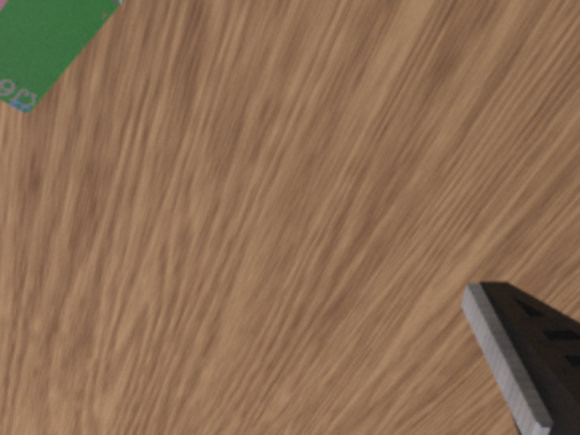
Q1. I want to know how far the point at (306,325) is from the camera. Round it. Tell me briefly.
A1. 31 centimetres or so.

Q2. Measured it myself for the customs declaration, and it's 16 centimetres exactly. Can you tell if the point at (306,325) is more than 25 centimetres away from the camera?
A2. No

